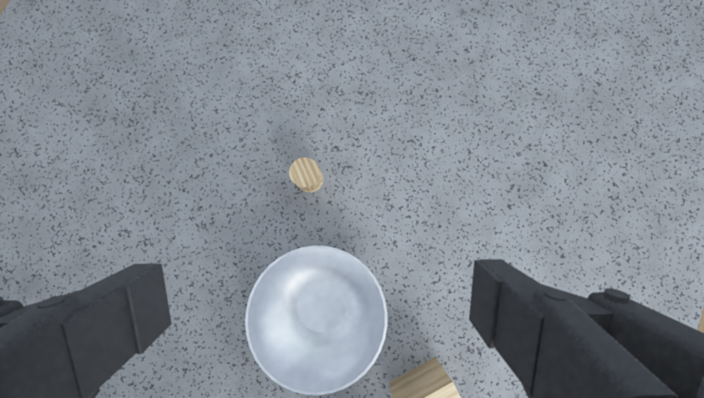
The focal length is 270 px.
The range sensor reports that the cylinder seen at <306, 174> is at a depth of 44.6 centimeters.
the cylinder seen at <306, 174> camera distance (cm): 44.6
